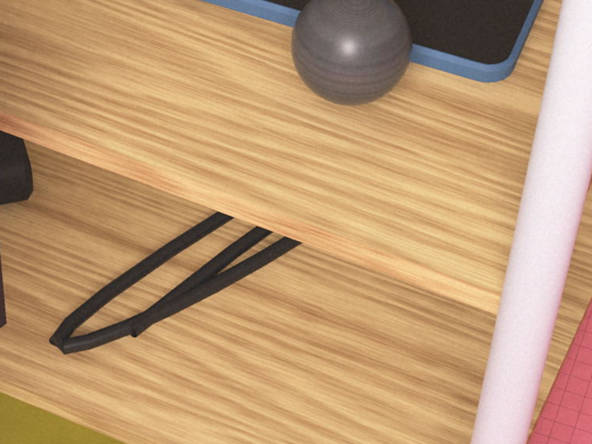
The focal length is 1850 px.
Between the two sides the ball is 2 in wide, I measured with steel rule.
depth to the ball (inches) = 30
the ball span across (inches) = 2
